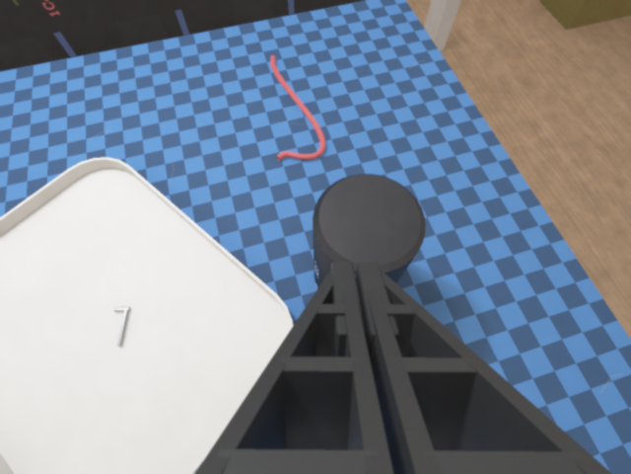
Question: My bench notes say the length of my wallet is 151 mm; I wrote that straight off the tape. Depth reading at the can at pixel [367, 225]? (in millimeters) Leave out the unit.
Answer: 225

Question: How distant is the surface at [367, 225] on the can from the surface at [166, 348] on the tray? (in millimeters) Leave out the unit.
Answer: 201

